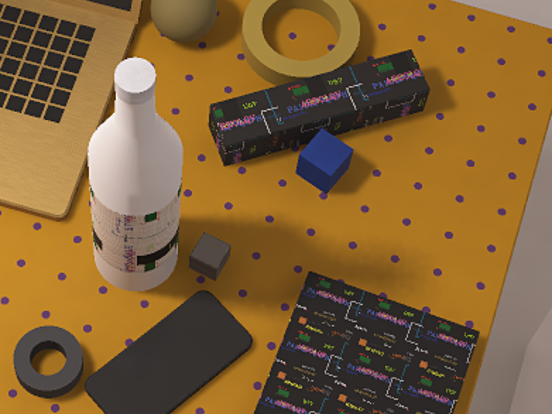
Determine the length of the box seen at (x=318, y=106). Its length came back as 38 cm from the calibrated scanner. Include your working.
Actual span ~ 38.0 cm (given)
So the length is 38.0 cm.
